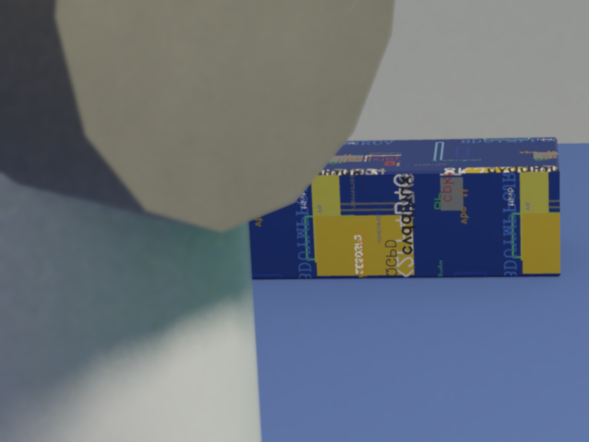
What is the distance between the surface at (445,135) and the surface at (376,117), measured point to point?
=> 16.9 centimeters
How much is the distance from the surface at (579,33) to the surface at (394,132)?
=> 76.2 centimeters
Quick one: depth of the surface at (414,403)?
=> 56 centimeters
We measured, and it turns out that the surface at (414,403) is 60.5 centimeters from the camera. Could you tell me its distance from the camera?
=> 60.5 centimeters
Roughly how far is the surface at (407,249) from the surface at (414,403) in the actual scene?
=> 11.3 centimeters
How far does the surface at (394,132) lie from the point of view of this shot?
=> 349 centimeters
